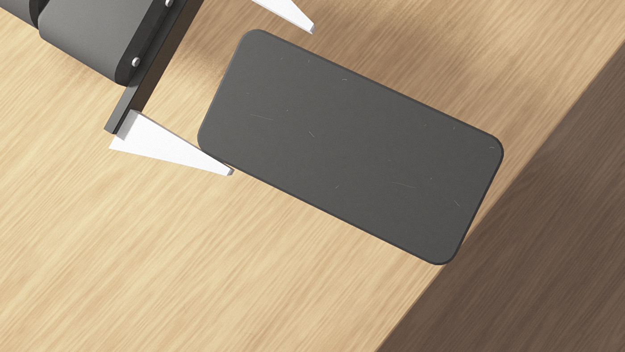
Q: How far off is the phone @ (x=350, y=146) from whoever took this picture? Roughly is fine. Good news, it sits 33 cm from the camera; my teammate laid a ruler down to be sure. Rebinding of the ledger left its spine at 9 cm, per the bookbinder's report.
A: 33 cm
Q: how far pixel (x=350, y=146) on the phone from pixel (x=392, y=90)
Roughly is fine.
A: ~3 cm
